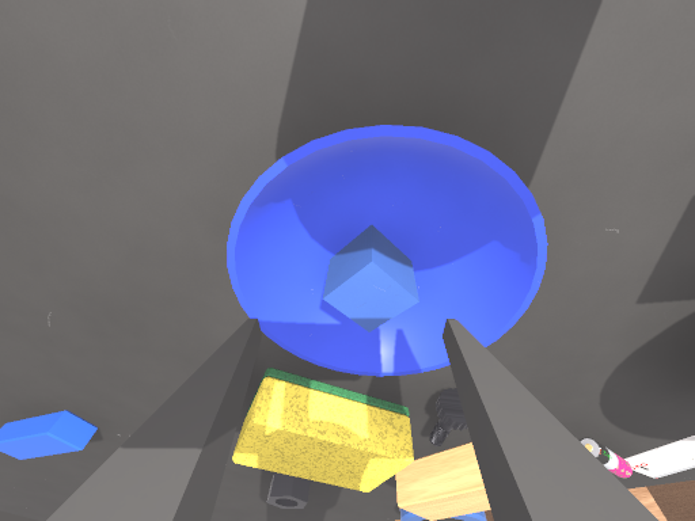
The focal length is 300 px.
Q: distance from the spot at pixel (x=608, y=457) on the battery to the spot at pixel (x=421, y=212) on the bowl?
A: 256 millimetres
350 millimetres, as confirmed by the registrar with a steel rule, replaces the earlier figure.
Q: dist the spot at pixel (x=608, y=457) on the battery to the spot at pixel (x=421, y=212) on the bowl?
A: 350 millimetres
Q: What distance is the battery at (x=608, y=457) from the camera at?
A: 305 millimetres
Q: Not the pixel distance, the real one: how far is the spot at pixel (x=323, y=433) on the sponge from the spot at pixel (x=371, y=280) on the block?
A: 168 millimetres
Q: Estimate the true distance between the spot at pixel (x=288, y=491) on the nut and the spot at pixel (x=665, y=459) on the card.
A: 449 millimetres
